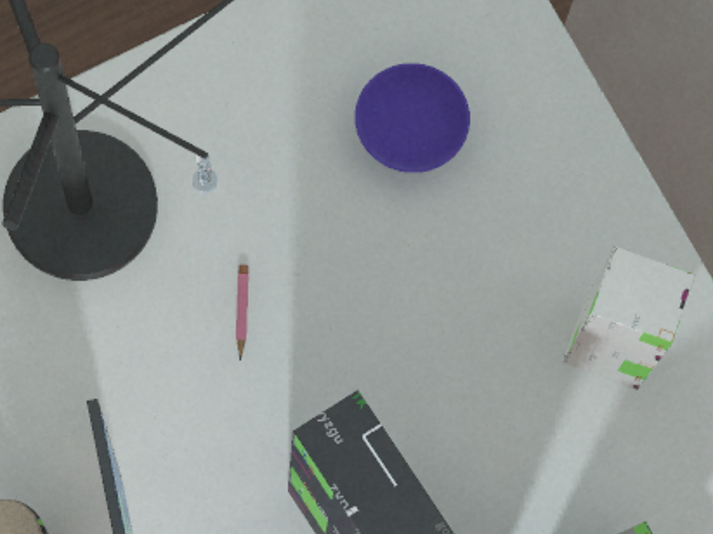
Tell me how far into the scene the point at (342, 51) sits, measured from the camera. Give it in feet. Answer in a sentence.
The depth is 7.2 feet.
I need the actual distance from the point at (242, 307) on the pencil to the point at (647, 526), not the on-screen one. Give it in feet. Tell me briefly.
Estimated: 1.3 feet.
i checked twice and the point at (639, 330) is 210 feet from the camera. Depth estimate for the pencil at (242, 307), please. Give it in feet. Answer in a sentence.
It's 6.9 feet away.
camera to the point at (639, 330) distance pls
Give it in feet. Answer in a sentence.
Roughly 6.4 feet. The 210 feet figure must have the wrong number or unit.
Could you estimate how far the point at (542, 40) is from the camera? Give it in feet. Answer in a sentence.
Its depth is about 7.2 feet.
